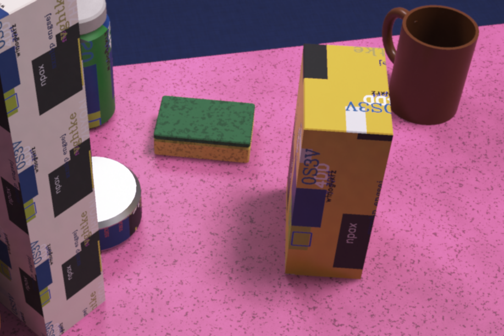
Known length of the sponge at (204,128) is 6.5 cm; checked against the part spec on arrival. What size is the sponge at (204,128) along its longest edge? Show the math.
Actual size ≈ 6.5 cm (from the question)
Answer: 6.5 cm
